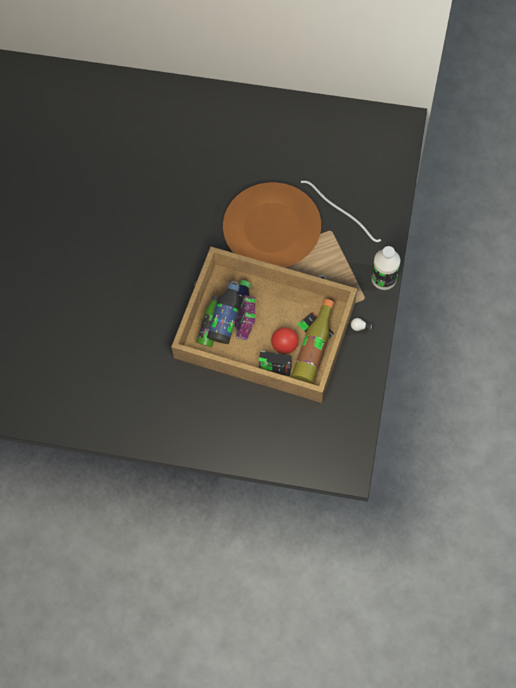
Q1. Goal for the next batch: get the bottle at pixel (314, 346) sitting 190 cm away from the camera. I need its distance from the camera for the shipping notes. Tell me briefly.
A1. Depth: 301 cm.

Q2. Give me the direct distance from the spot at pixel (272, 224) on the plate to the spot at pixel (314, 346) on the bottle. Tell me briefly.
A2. That's roughly 40 cm.

